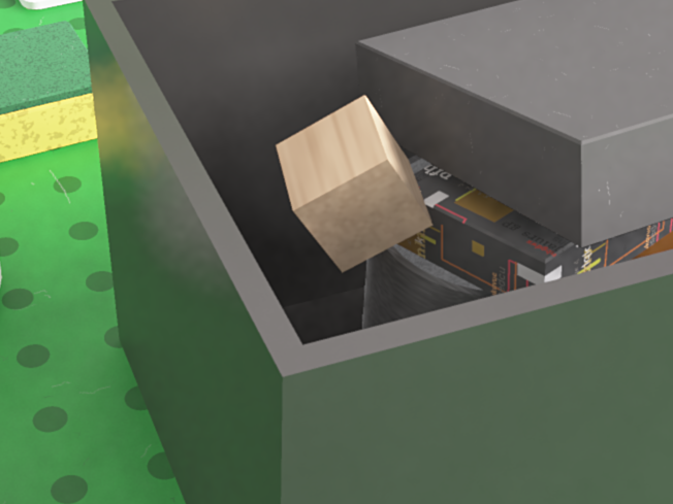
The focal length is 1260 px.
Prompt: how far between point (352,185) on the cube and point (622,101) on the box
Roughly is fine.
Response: approximately 3 inches

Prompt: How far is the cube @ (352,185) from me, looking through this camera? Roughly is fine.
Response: approximately 16 inches

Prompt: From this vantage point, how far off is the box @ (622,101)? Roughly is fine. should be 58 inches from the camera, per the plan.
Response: approximately 15 inches

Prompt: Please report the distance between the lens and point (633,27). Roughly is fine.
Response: approximately 17 inches

